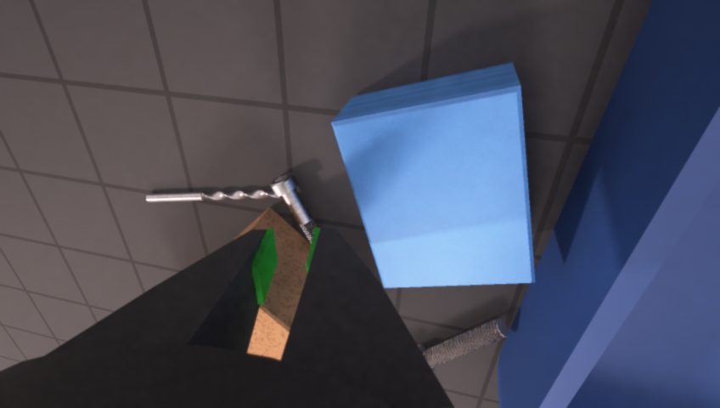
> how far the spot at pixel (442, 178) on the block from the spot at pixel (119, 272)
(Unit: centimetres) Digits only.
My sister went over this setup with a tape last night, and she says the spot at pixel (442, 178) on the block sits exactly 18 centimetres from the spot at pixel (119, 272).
18
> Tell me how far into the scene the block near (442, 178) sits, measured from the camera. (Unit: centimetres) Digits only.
10.2
